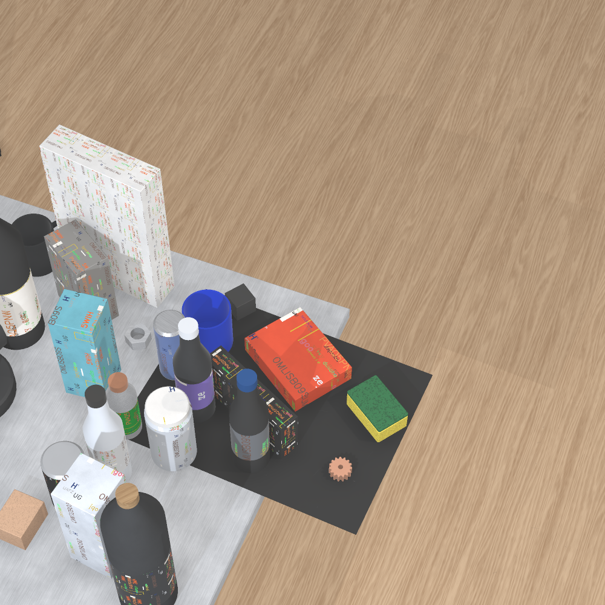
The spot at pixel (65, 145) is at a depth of 6.7 ft.
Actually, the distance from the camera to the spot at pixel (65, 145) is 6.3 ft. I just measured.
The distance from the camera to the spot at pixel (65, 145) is 6.3 ft.
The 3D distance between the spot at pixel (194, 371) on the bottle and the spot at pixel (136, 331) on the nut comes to 0.8 ft.
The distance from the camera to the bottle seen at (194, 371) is 6.1 ft.
